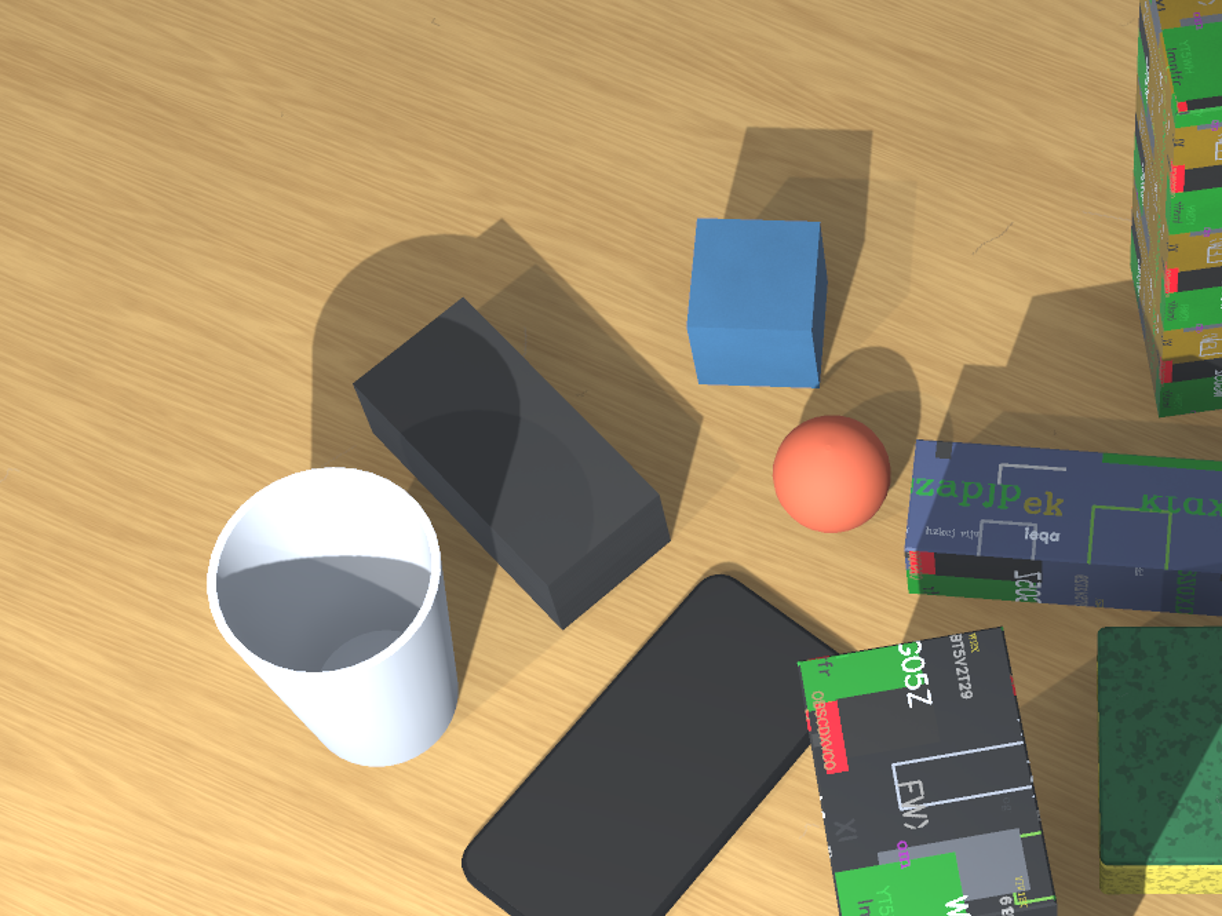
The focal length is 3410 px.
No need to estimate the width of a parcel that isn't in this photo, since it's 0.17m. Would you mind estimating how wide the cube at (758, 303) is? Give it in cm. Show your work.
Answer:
Depth ≈ 123.9 cm
Opposite edges: (688, 300), (825, 305)
Apparent span = √((825 - 688)² + (305 - 300)²) = 137 px
Physical span = depth × apparent span / focal length = 123.9 × 137 / 3410 = 5.0 cm
